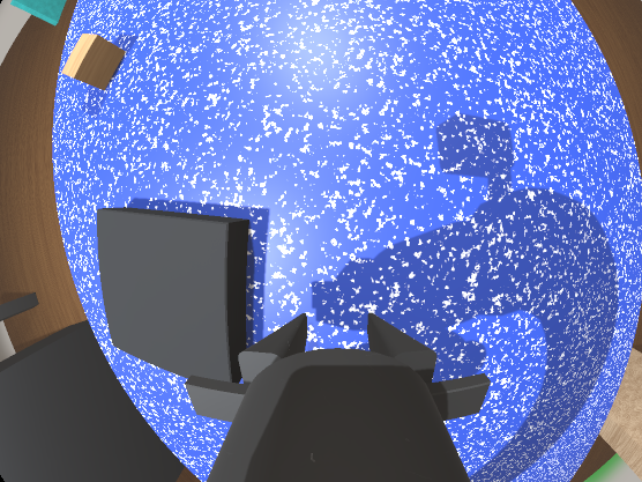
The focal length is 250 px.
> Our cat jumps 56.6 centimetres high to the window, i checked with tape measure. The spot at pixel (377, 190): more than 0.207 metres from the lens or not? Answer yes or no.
no
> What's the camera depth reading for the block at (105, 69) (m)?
0.12
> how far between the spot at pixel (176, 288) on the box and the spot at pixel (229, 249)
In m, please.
0.038
